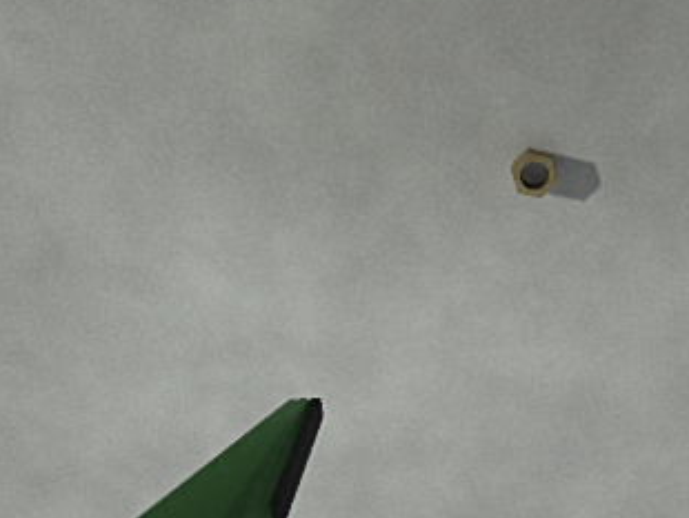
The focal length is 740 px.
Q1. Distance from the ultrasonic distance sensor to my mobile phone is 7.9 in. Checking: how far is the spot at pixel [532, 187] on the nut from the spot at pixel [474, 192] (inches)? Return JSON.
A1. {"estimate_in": 0.6}

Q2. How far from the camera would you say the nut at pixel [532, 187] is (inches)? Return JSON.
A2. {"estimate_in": 6.6}

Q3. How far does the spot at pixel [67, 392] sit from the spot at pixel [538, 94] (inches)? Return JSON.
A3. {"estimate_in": 5.9}

